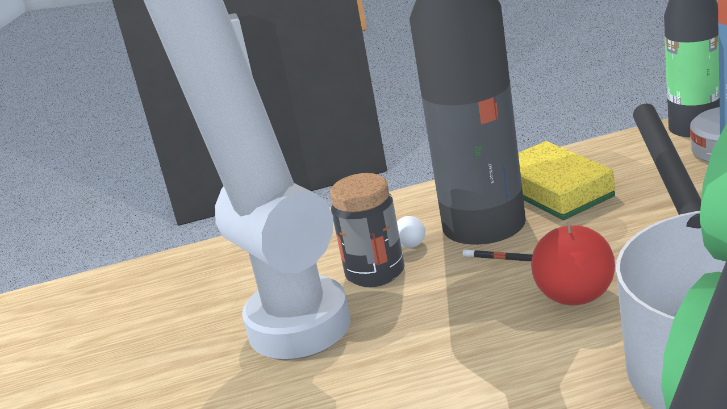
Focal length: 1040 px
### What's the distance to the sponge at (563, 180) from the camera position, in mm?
1079

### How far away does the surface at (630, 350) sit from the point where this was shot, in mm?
802

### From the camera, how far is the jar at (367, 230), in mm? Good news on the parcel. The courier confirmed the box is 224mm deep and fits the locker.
984

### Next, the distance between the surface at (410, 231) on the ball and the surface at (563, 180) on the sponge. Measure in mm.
170

